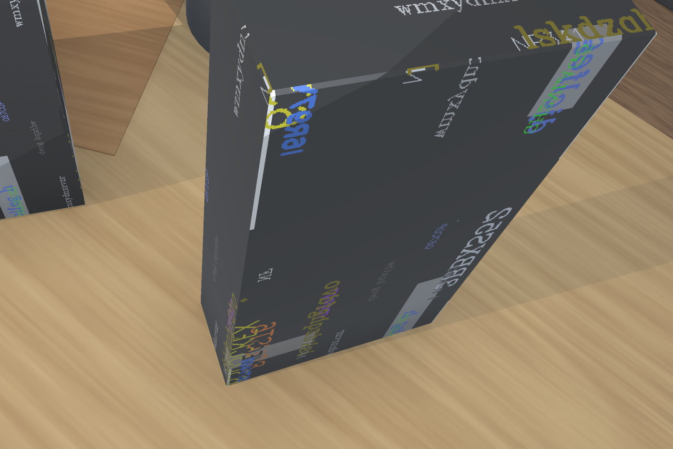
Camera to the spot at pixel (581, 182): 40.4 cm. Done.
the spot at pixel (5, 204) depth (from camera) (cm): 31.2
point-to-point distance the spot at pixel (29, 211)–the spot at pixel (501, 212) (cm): 22.2
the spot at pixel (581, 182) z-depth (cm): 40.4
